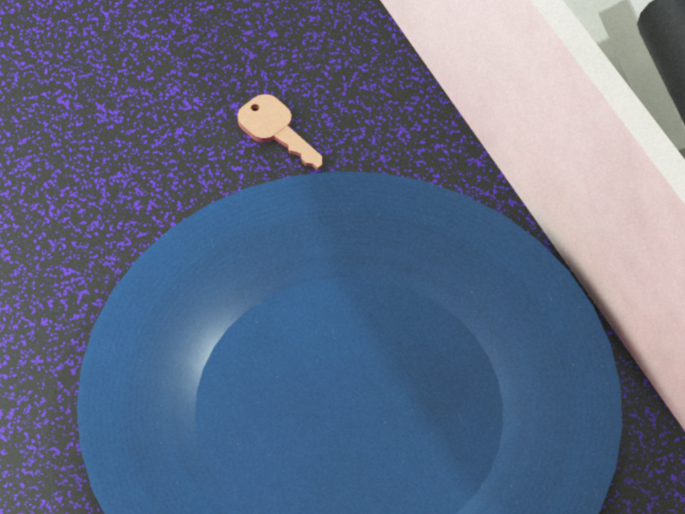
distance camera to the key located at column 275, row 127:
930 mm
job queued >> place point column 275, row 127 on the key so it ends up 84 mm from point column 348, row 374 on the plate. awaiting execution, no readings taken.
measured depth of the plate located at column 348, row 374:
866 mm
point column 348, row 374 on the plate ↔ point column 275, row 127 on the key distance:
126 mm
